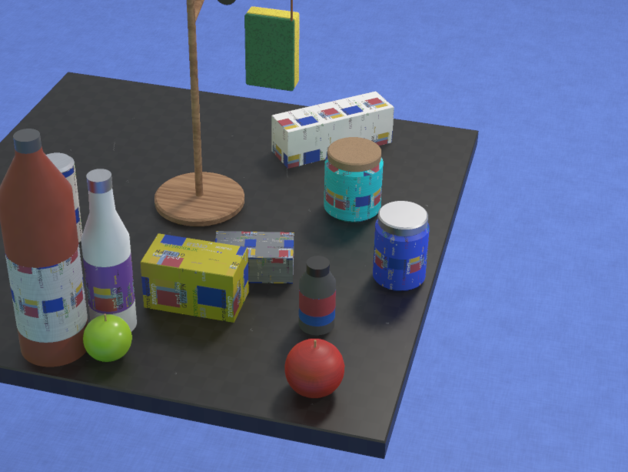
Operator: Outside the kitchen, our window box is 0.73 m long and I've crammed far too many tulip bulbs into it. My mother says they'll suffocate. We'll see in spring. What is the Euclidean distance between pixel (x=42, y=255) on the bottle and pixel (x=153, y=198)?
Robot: Roughly 0.43 m.
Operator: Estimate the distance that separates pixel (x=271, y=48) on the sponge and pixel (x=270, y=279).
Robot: Roughly 0.32 m.
